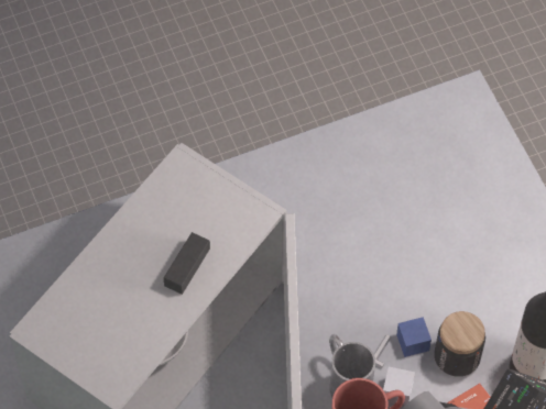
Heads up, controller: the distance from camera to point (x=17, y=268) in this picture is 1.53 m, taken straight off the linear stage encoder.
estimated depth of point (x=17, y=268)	1.53 m
